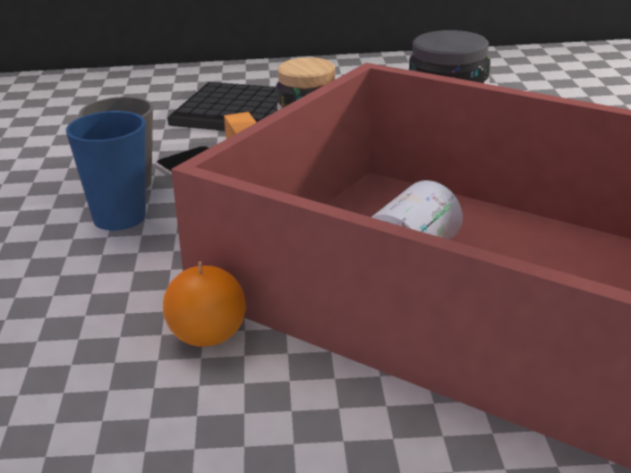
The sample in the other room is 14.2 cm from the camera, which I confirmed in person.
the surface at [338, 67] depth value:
127.2 cm.
